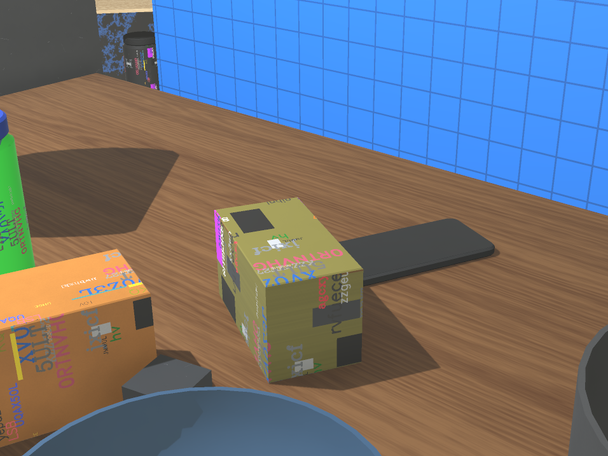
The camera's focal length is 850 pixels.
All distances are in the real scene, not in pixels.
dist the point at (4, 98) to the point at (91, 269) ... 704 mm
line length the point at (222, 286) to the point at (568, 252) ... 302 mm
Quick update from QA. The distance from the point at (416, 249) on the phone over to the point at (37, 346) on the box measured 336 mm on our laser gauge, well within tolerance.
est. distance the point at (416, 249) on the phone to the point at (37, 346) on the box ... 336 mm
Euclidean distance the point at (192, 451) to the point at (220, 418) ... 23 mm
